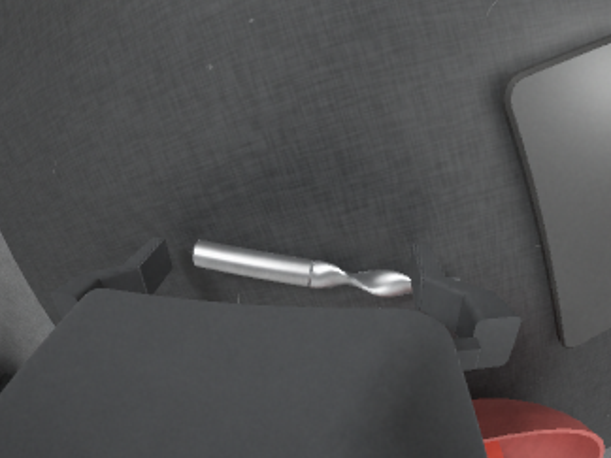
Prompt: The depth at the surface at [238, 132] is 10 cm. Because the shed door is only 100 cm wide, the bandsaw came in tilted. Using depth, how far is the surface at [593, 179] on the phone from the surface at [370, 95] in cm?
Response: 7.2 cm.

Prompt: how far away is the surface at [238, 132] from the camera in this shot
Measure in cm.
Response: 10 cm.

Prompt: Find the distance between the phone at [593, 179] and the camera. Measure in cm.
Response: 8.5 cm.

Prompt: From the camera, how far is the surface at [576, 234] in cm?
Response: 9.3 cm.

